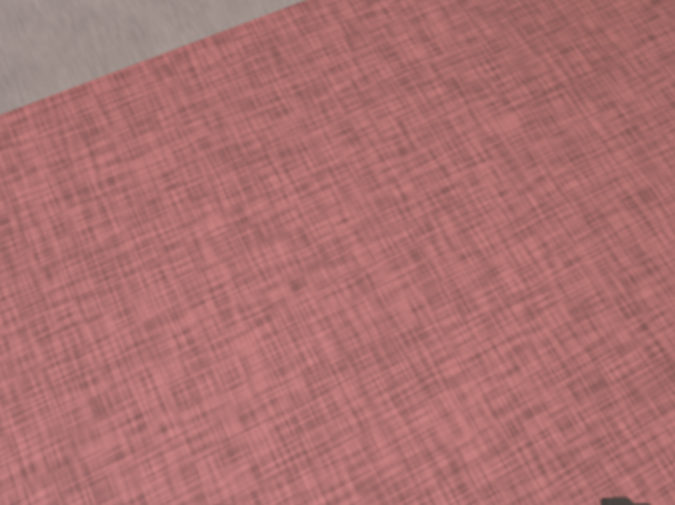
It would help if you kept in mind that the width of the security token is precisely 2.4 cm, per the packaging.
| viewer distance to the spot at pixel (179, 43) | 119 cm |
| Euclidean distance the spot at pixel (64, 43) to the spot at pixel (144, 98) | 93 cm |
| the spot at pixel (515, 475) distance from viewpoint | 31 cm |
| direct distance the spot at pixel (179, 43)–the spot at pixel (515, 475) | 107 cm |
